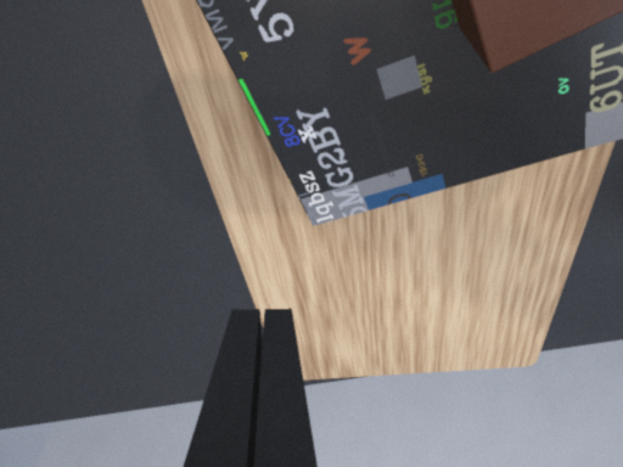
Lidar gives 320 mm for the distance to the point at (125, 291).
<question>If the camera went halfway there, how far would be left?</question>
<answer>160 mm</answer>
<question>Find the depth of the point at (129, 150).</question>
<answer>240 mm</answer>
